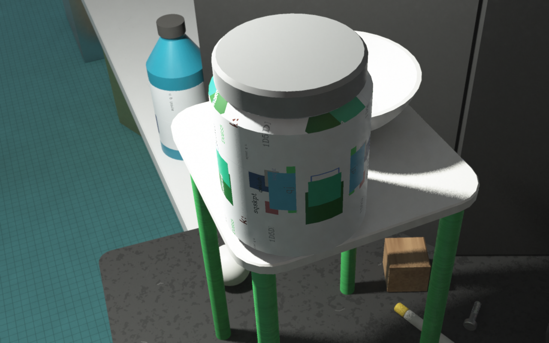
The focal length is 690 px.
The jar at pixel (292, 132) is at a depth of 12.1 inches.
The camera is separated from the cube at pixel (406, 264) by 24.7 inches.
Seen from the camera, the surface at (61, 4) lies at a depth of 113.6 inches.
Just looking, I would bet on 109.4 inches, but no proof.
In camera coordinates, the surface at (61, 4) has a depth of 113.6 inches.
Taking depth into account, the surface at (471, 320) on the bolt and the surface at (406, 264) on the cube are 2.9 inches apart.
